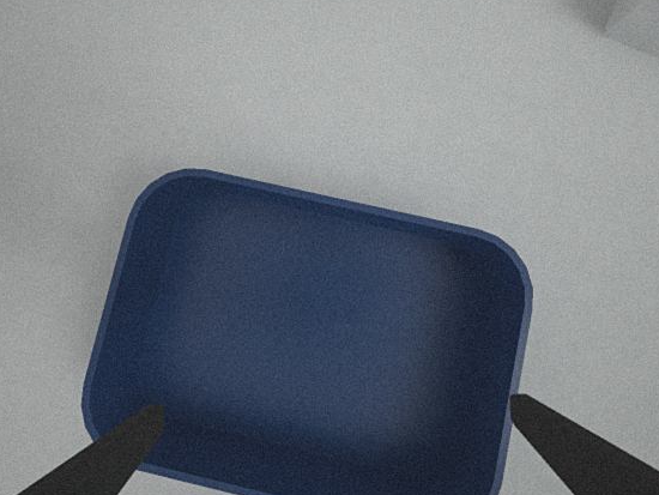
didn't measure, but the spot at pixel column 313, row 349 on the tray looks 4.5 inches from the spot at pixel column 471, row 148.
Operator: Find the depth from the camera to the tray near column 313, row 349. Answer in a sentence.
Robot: Along the camera's viewing axis, the tray near column 313, row 349 is 7.3 inches out.
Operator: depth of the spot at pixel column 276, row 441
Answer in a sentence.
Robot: Seen from the camera, the spot at pixel column 276, row 441 lies at a depth of 7.2 inches.
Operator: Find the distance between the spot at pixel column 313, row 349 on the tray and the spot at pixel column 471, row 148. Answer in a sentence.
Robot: The vector from the spot at pixel column 313, row 349 on the tray to the spot at pixel column 471, row 148 has a length of 5.3 inches.
